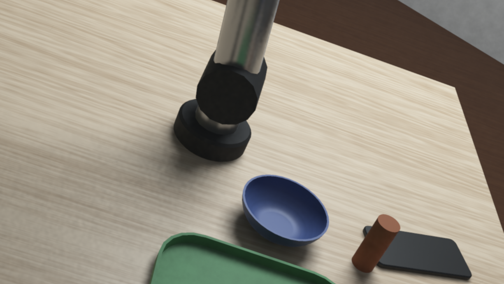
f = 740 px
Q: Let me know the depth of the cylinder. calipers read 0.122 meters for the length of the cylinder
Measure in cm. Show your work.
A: True size = 12.2 cm, as given
Edge pixels: (358, 269), (392, 217)
Apparent size = sqrt((392 - 358)^2 + (269 - 217)^2) = 62 px
Distance from the camera = focal length * true size / apparent size = 740 * 12.2 / 62 = 145.6 cm
